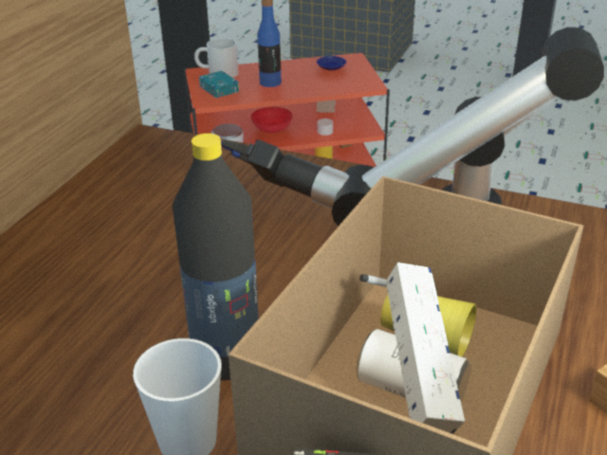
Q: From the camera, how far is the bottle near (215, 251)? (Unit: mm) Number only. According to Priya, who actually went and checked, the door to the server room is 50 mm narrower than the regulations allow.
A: 848
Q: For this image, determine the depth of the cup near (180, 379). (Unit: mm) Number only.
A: 877
